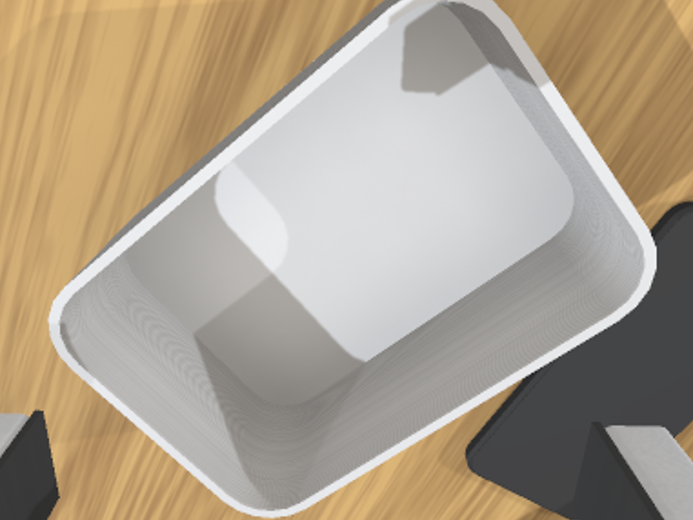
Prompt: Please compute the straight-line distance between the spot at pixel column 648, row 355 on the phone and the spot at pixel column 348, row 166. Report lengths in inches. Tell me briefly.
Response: approx 5.8 inches

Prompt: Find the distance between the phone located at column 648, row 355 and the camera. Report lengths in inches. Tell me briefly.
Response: 9.9 inches.

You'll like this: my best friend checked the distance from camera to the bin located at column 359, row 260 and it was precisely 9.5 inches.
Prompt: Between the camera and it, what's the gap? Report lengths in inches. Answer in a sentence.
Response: The stated value is 9.5 inches.

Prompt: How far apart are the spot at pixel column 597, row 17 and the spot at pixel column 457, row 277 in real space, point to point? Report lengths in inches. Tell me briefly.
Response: 4.1 inches

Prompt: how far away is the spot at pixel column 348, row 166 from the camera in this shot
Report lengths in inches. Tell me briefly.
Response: Depth: 8.9 inches.

